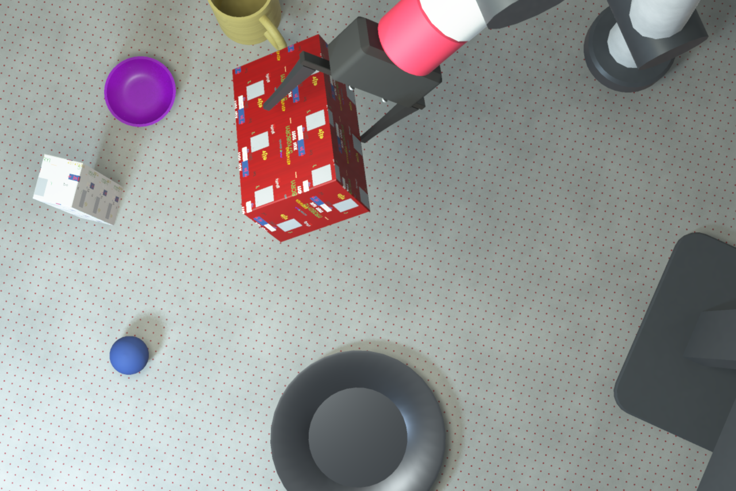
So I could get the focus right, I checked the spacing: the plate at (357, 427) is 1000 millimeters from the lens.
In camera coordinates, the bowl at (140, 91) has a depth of 1025 millimeters.
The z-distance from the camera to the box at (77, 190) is 878 millimeters.
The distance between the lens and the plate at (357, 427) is 1000 millimeters.
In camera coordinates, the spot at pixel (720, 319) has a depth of 937 millimeters.
